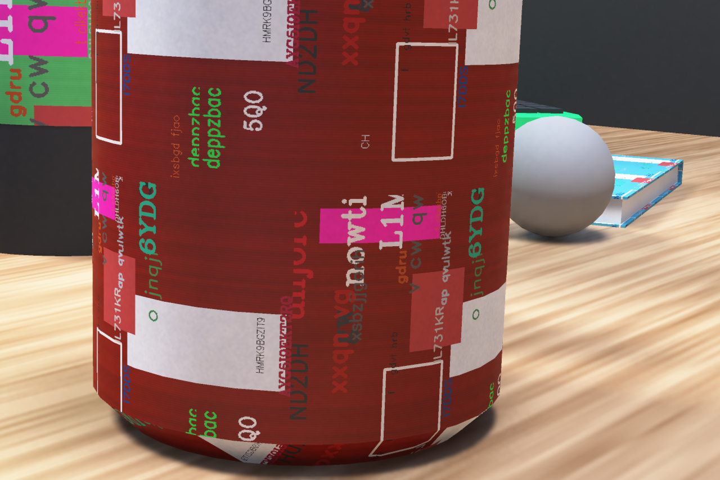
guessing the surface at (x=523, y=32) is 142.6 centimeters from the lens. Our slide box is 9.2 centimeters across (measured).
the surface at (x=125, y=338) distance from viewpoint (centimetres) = 21.6
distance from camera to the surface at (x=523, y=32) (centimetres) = 93.1
